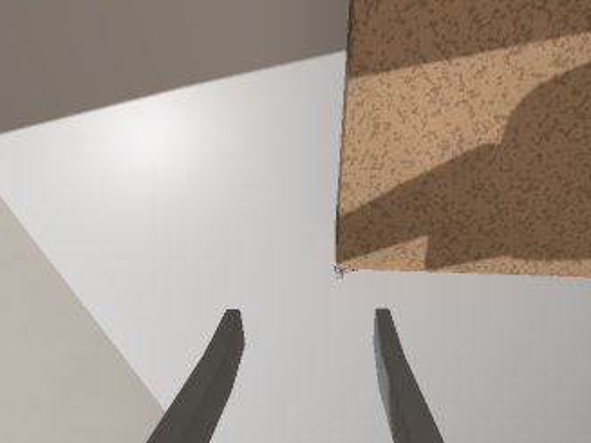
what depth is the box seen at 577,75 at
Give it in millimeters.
123 mm
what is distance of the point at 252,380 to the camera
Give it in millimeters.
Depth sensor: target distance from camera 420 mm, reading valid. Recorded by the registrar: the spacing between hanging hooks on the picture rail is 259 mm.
420 mm
